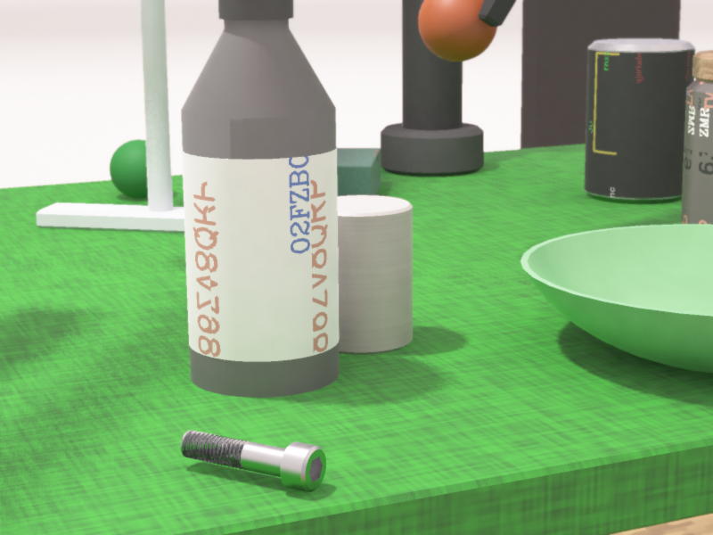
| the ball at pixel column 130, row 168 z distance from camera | 99.5 centimetres |
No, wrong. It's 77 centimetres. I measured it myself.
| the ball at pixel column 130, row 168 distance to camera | 77 centimetres |
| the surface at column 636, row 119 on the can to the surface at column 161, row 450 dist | 42.7 centimetres |
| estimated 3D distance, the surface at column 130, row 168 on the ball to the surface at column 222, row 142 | 35.9 centimetres |
